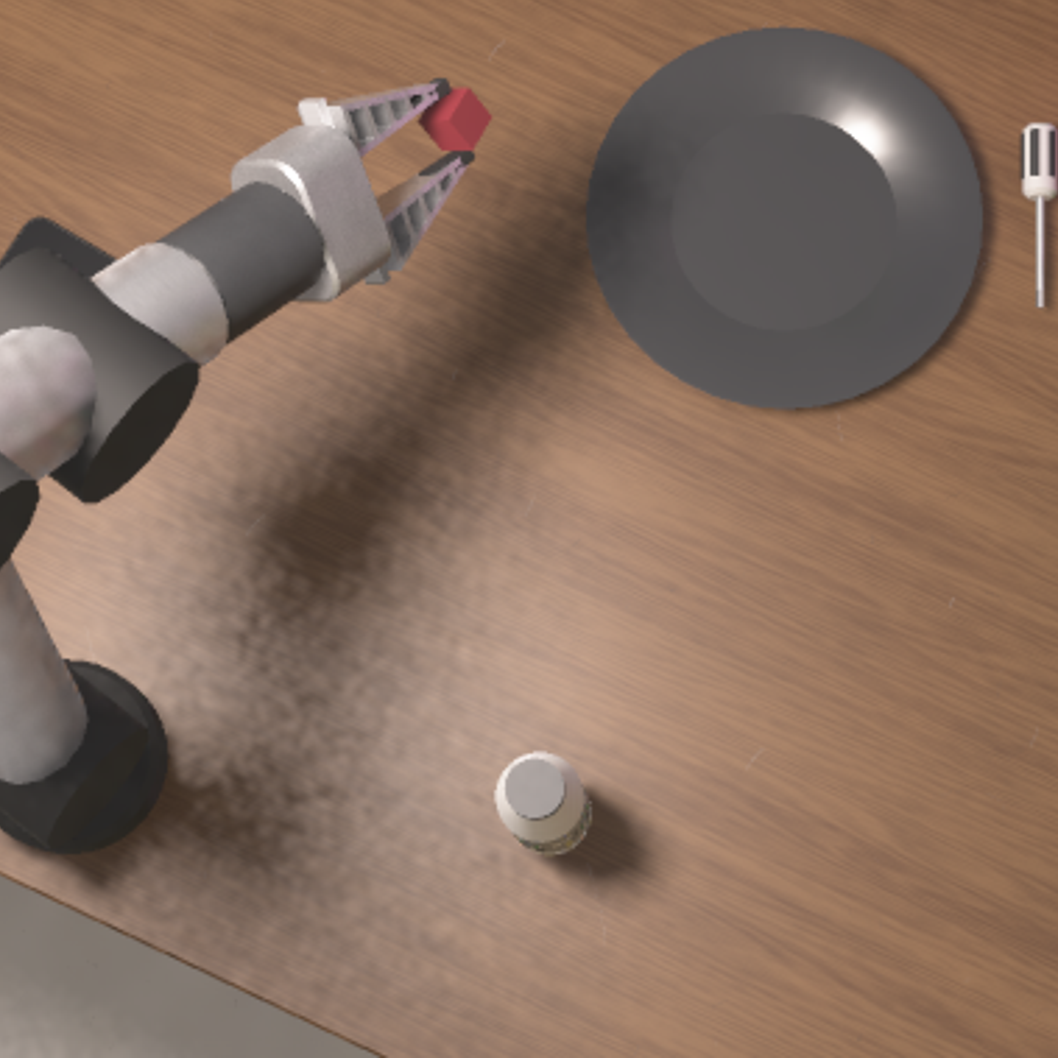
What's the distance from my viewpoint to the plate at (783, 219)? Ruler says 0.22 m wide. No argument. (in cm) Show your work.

True size ≈ 22.0 cm (given)
Edge pixels: (587, 219), (981, 219)
Size in the image = 981 - 587 = 394 px
Focal length ≈ 3180 px
Depth = focal length * true size / size in the image = 3180 * 22.0 / 394 = 177.6 cm
